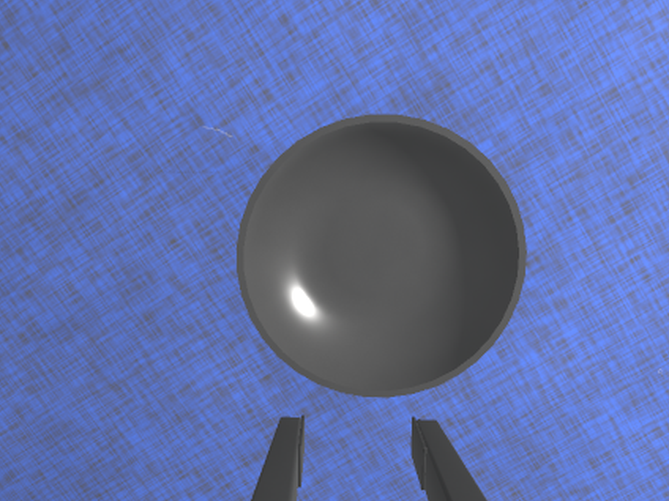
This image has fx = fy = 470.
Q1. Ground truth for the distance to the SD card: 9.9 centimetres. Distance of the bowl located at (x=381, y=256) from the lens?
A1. 22 centimetres

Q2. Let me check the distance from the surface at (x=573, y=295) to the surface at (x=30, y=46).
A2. 27.5 centimetres

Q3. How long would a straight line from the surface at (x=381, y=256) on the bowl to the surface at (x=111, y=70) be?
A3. 14.9 centimetres

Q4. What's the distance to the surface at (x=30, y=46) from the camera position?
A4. 20.6 centimetres

